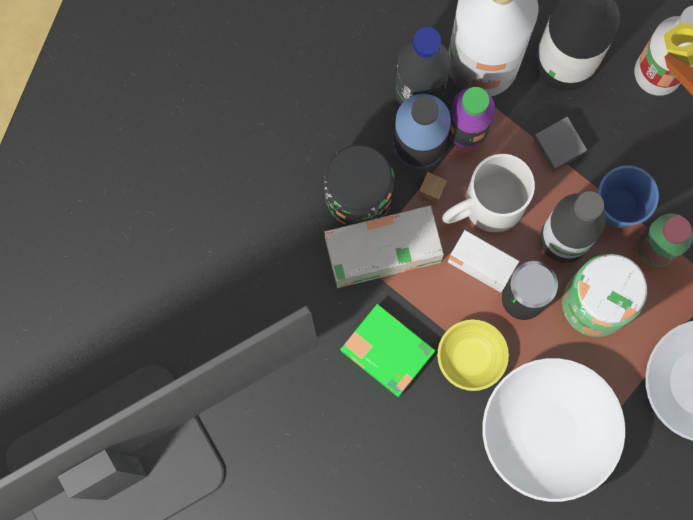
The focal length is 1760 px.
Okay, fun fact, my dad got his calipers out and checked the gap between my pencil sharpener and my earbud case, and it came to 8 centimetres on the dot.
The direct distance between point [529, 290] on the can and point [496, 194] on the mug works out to 19 centimetres.
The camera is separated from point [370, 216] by 205 centimetres.
